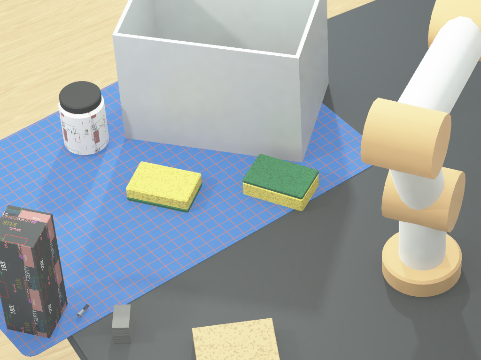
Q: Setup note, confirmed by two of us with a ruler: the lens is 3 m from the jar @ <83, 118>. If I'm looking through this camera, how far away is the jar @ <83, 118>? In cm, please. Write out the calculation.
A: Depth = 300.0 cm (your figure)
So the depth is 300.0 cm.
